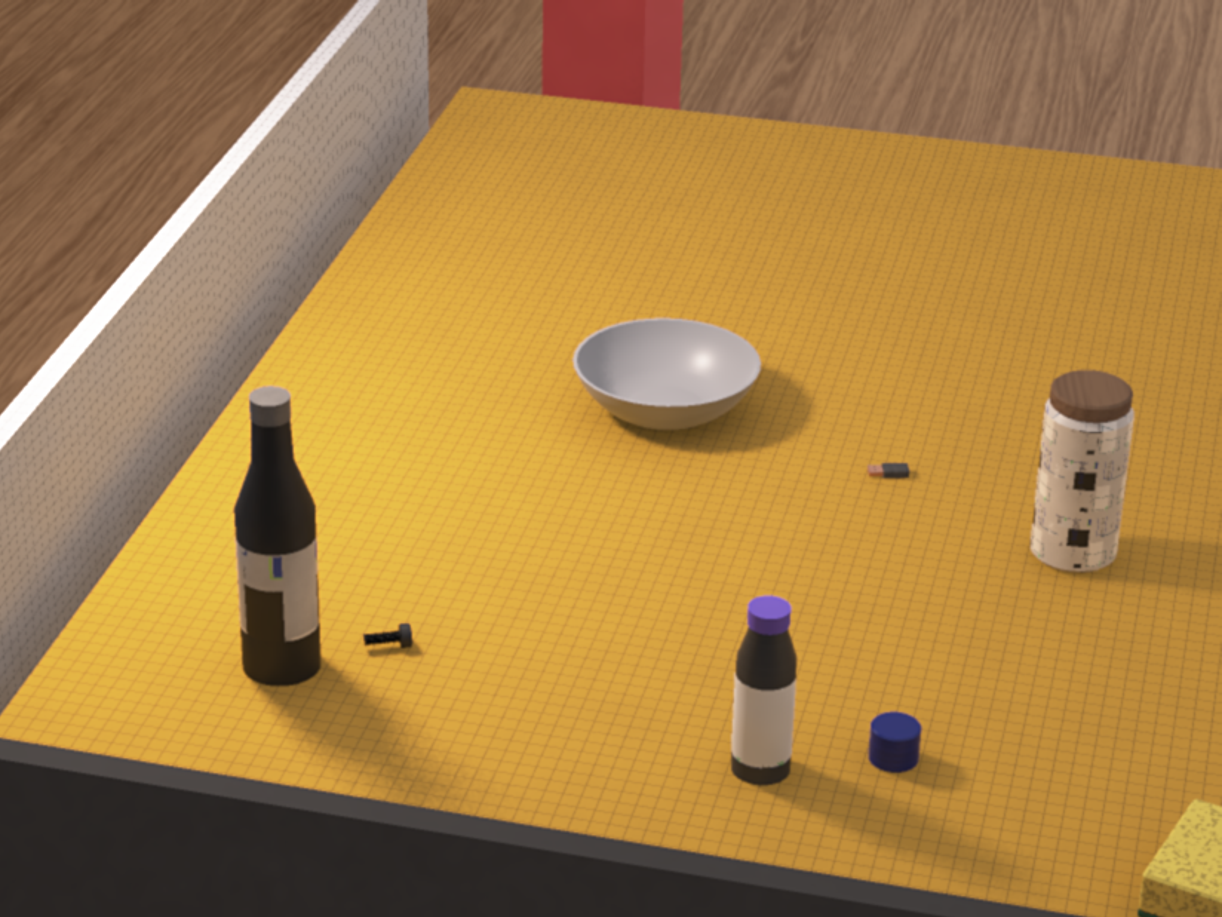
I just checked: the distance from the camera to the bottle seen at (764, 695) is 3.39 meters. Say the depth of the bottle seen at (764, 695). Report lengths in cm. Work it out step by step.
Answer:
Depth ≈ 339.0 cm (given)
There's nothing to calculate: the depth is 339.0 cm.
